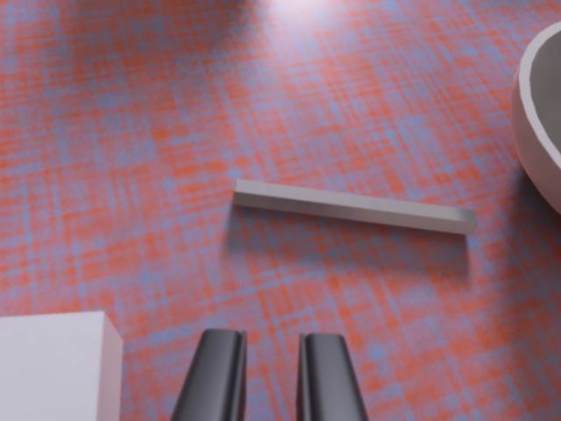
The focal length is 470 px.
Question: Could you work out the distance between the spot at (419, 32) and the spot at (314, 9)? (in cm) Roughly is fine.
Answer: around 4 cm

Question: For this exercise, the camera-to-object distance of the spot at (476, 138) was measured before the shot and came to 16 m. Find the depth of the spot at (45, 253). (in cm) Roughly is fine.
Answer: around 12 cm

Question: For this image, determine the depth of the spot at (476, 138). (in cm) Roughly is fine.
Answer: I think there's been a mix-up: it looks like 16 cm, not 16 m.

